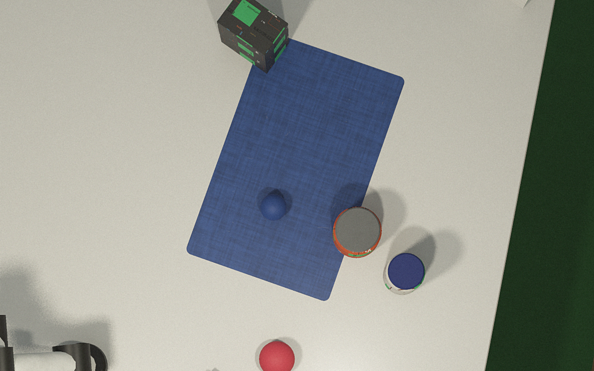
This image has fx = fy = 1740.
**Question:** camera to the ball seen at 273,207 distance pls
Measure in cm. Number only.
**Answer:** 276

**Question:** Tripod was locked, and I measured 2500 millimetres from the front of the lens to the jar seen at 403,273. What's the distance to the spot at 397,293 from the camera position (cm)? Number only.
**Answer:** 258

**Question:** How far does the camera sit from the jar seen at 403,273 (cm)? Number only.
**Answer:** 250

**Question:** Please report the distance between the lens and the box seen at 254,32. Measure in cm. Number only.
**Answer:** 251

